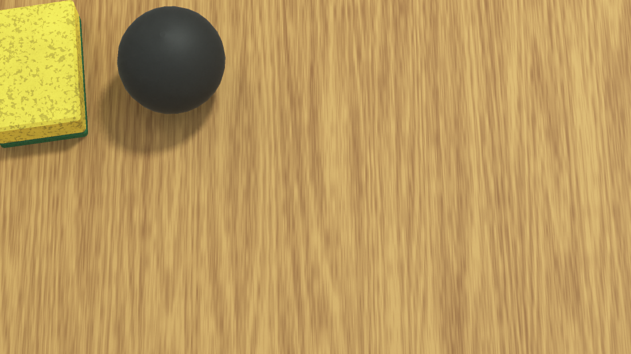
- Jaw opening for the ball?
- I'd put it at 65 mm.
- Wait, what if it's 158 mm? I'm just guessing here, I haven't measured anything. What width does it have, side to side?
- Close to 65 mm.
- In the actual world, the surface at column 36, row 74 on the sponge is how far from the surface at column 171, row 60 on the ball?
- It comes to 99 mm.
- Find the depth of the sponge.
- The camera is 1068 mm from the sponge.
